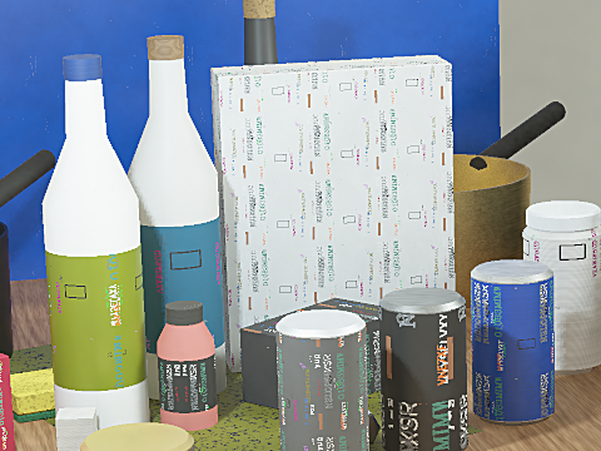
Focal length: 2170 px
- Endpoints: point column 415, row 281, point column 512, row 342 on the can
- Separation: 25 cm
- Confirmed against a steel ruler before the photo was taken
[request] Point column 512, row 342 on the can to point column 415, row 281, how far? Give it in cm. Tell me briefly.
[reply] 25 cm, as you mentioned.
